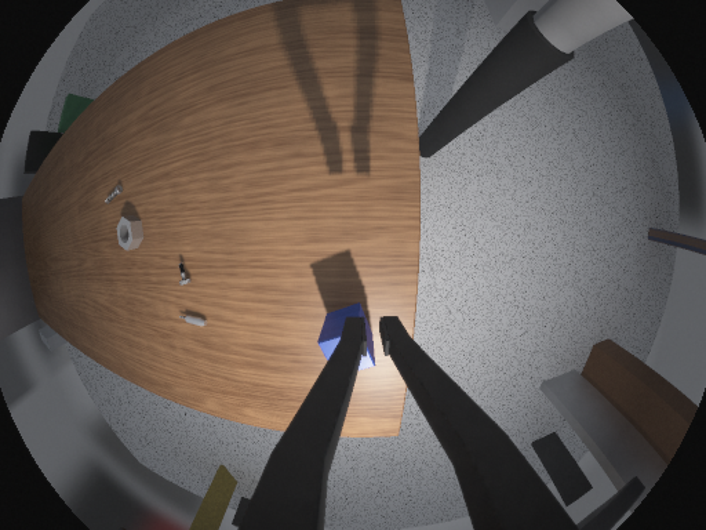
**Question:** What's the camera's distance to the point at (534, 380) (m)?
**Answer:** 1.101 metres.

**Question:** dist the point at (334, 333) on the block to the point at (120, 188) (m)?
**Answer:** 0.343 metres.

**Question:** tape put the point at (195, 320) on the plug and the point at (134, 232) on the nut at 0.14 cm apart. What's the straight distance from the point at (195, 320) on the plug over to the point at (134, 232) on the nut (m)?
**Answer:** That 0.14 cm doesn't fit this picture. I'd estimate 0.137 metres.

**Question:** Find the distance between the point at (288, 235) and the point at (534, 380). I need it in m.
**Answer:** 1.765 metres.

